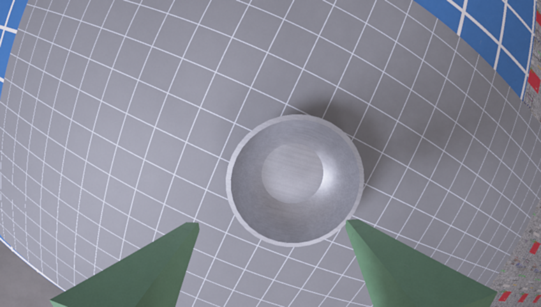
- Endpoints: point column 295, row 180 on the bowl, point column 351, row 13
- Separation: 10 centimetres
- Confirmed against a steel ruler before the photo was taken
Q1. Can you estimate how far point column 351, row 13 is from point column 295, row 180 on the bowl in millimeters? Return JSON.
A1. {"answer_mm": 100}

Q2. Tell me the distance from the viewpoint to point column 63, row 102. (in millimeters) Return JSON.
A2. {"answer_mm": 134}

